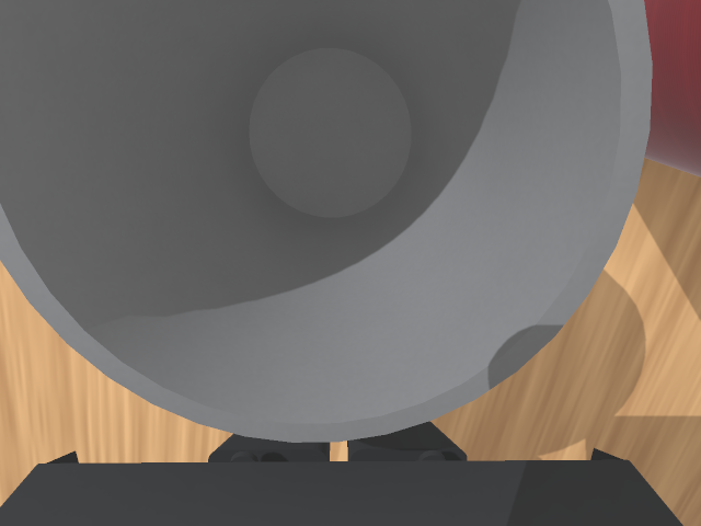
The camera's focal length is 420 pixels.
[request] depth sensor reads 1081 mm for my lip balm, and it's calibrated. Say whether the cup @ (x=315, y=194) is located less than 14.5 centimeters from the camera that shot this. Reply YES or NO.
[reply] YES
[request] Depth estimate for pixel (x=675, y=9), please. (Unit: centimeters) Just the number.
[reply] 6.8
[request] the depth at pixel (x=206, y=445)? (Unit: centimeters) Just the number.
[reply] 15.1
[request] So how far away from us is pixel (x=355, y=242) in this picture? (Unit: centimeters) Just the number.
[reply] 10.3
